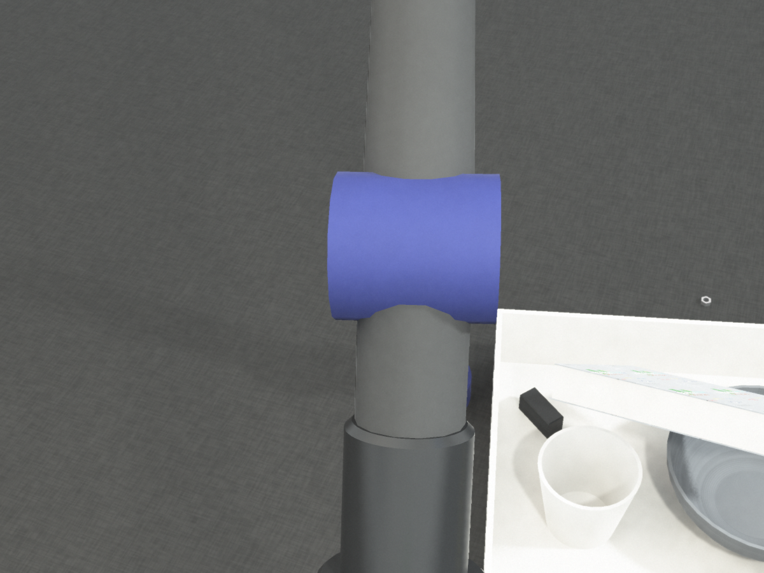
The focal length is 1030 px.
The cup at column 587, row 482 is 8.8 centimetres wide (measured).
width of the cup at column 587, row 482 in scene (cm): 8.8
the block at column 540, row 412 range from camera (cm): 103
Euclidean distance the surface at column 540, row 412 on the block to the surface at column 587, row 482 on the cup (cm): 8.8
